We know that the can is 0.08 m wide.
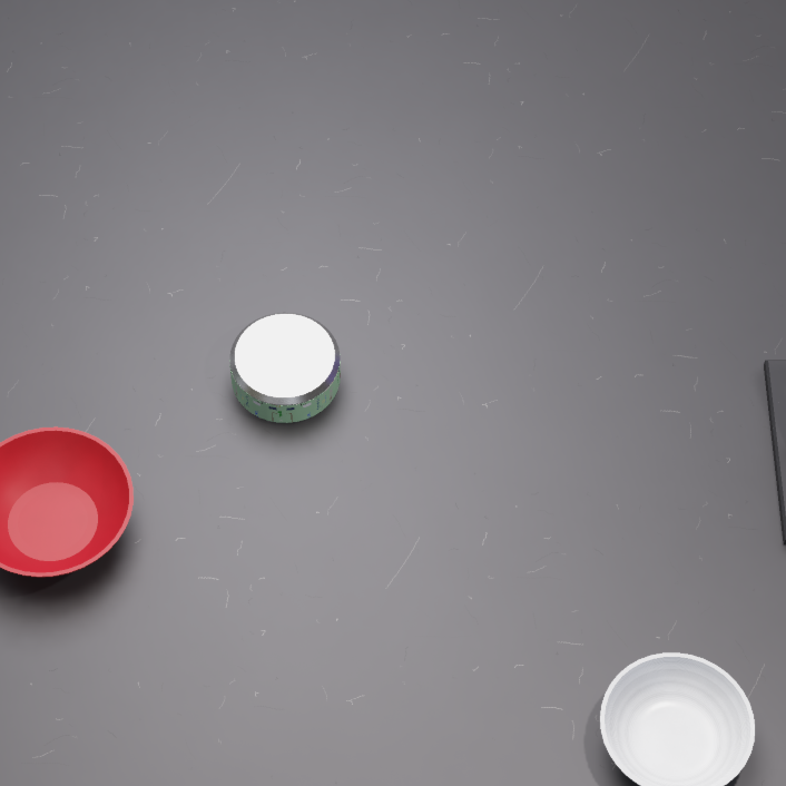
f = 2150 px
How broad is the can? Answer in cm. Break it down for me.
True span = 8.0 cm (as stated)
No estimate is needed, so the answer is 8.0 cm.
